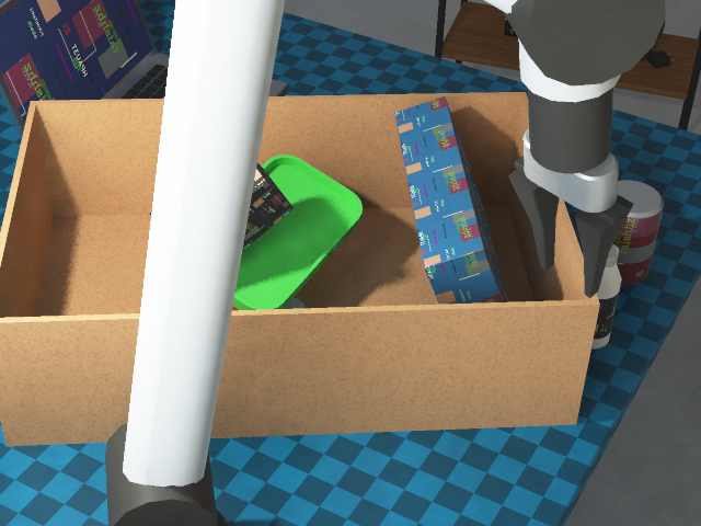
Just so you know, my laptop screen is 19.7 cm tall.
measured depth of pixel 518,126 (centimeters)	156.5
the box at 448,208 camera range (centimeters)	134.6
